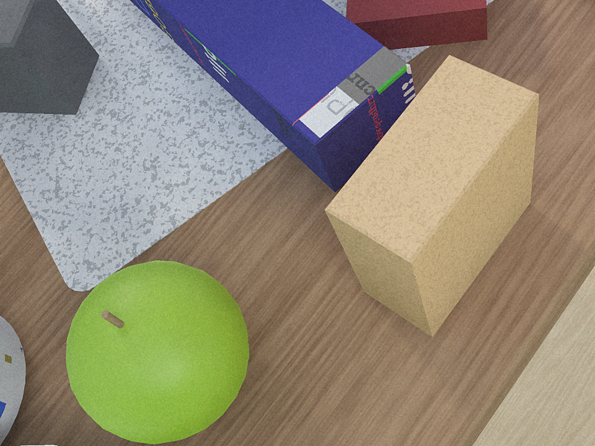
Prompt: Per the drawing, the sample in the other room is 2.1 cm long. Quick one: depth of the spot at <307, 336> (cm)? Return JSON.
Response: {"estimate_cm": 26.3}

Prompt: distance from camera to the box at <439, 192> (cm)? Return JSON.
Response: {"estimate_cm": 19.7}

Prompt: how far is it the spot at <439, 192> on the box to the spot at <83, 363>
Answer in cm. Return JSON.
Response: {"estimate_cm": 12.3}

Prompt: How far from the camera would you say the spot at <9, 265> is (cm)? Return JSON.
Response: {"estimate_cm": 31.4}

